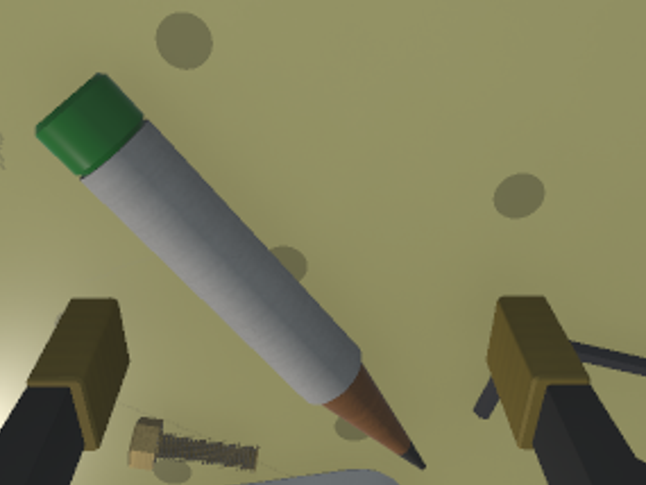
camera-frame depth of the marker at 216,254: 0.101 metres.
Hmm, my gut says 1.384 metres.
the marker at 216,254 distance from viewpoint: 0.101 metres.
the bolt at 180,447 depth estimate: 0.136 metres.
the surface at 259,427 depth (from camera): 0.141 metres.
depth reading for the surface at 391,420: 0.127 metres.
